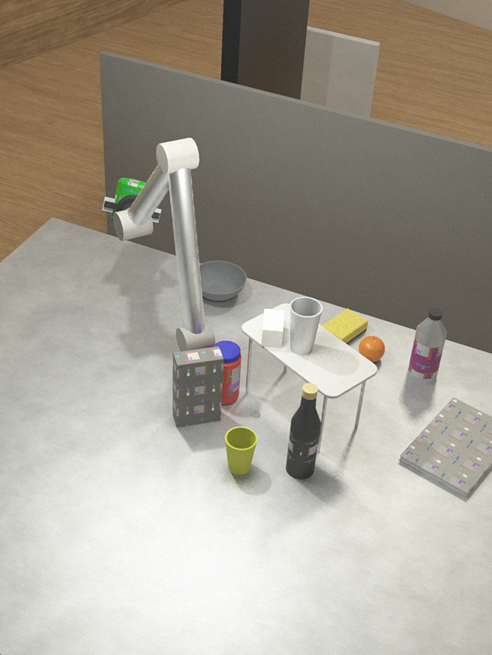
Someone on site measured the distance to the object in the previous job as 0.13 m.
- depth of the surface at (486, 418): 2.21 m
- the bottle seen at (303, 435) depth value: 1.97 m
